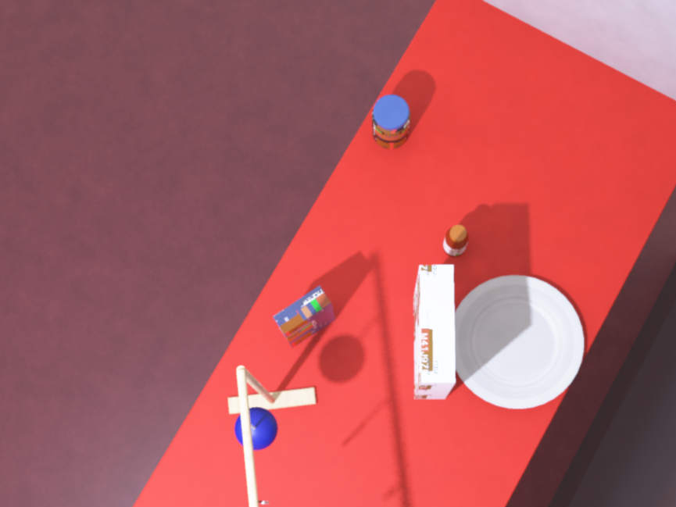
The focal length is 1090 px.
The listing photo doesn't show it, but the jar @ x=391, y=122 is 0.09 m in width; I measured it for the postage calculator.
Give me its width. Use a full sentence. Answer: Width-wise, the jar @ x=391, y=122 comes in at 0.09 m.
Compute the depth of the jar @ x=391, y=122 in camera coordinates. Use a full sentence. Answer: Measured from the camera, the jar @ x=391, y=122 is 2.6 m away.
